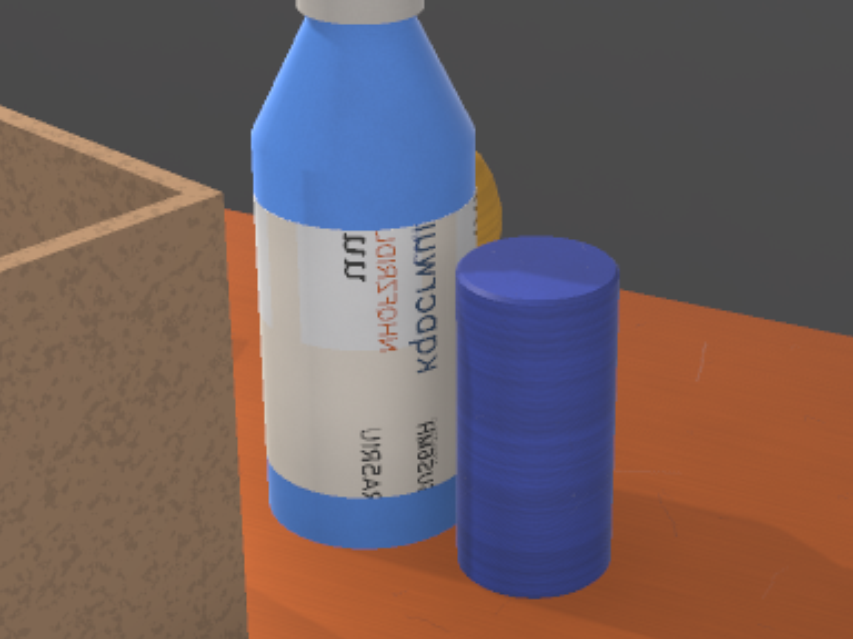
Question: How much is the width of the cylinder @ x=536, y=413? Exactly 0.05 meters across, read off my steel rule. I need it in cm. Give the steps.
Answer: Actual size ≈ 5.0 cm (given)
Answer: 5.0 cm
